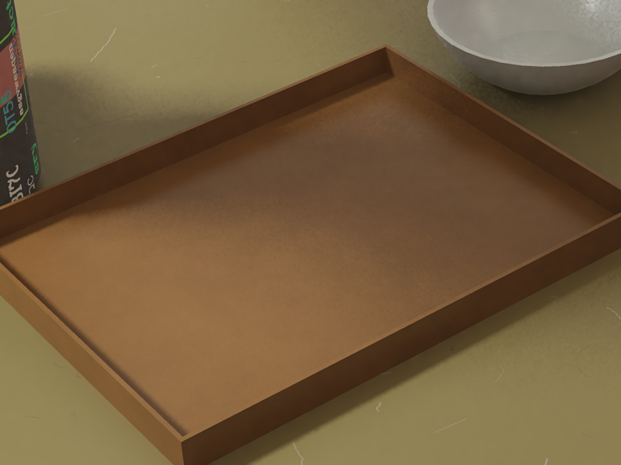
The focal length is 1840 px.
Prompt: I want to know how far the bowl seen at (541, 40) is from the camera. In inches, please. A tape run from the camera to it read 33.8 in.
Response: 33.8 in.

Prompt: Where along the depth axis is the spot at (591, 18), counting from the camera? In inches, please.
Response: 33.8 in.

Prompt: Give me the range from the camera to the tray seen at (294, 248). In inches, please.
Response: 29 in.

